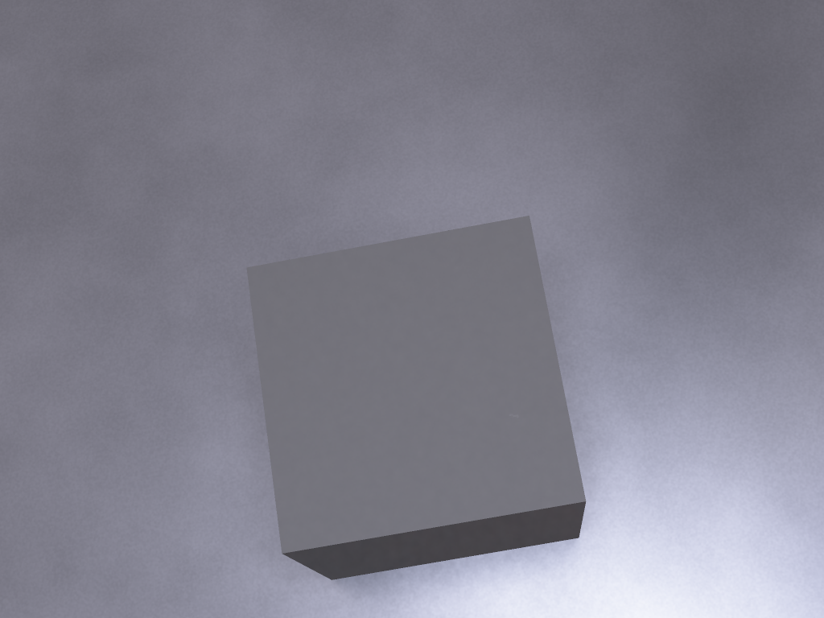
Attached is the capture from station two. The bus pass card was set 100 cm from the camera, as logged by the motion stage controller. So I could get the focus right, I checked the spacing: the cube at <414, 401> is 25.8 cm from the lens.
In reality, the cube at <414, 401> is 6.1 cm wide.
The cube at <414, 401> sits 25.8 cm from the camera.
